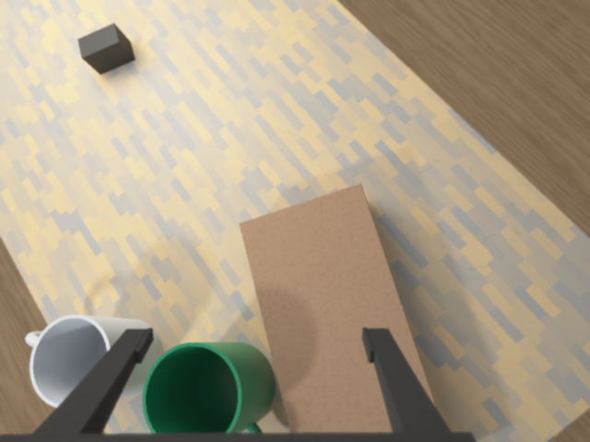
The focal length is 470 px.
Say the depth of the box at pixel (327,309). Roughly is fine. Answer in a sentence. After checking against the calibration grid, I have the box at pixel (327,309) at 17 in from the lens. The answer is 17 in.
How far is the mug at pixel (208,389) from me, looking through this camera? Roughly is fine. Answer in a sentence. It's 19 in away.
